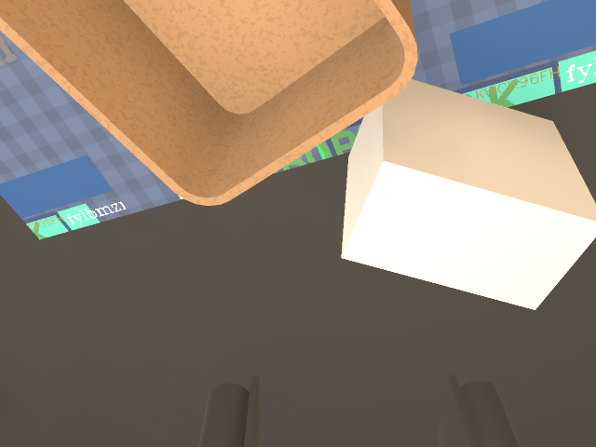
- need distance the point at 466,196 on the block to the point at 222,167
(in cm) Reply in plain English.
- About 8.3 cm, straight-line.
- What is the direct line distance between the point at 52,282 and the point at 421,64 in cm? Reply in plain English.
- Around 23.1 cm, point to point.
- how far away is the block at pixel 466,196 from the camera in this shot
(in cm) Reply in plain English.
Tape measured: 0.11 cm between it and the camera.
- 0.11 cm can't be right. It looks like about 16.2 cm.
